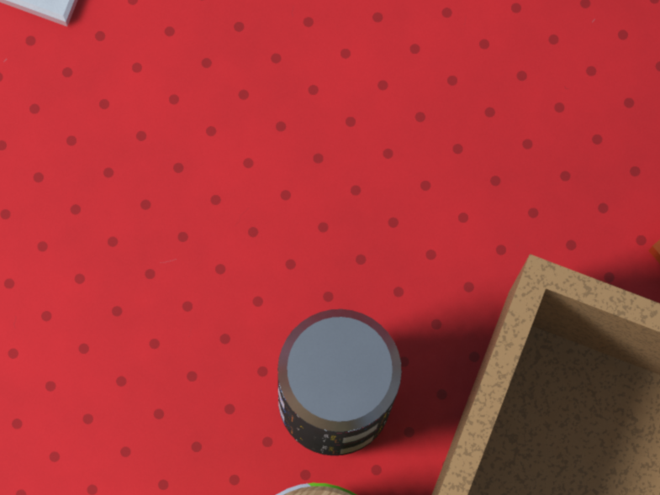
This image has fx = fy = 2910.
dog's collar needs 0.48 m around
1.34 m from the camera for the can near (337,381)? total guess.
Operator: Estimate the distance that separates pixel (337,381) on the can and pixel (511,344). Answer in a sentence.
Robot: That's roughly 0.08 m.
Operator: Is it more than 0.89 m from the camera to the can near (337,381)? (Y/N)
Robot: Y
